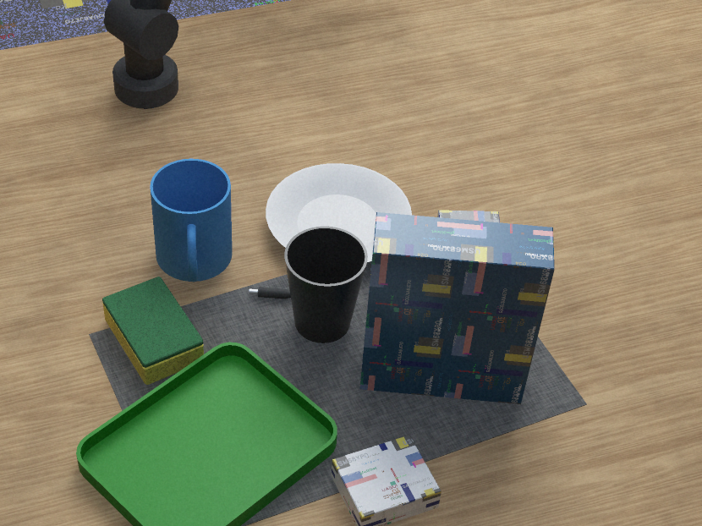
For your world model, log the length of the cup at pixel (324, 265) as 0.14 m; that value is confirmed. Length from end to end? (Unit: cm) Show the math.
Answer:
Actual size ≈ 14.0 cm (your figure)
There's nothing to calculate: the length is 14.0 cm.
